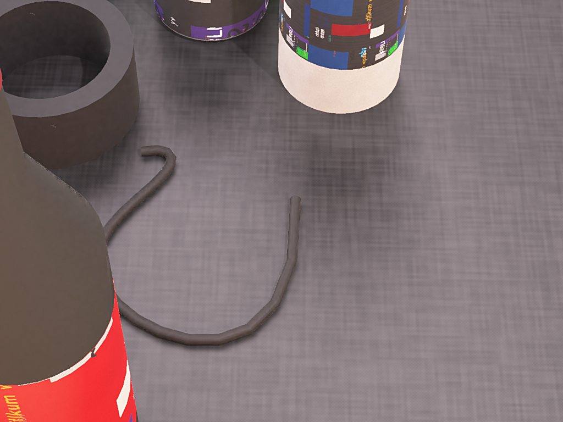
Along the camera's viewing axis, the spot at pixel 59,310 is 45.3 centimeters out.
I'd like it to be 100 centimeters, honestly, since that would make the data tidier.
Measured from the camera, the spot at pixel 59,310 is 45.3 centimeters away.
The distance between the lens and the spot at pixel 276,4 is 80.5 centimeters.
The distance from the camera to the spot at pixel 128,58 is 71.2 centimeters.
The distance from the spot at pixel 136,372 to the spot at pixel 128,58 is 18.3 centimeters.
